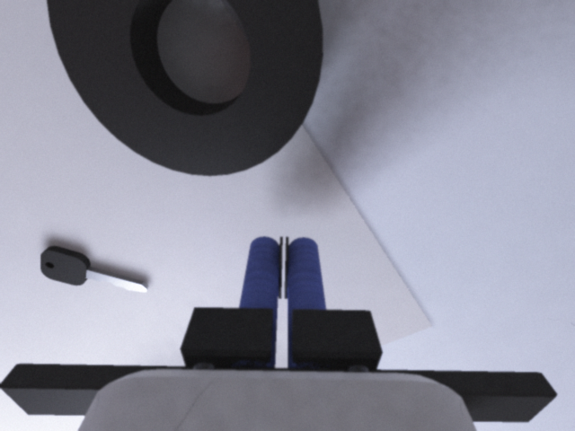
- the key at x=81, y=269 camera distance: 13.8 cm
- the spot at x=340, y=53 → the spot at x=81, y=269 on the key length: 15 cm
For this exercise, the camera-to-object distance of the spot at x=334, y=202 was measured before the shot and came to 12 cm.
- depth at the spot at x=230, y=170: 9.2 cm
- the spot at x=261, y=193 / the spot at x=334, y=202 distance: 3.1 cm
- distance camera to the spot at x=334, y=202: 12 cm
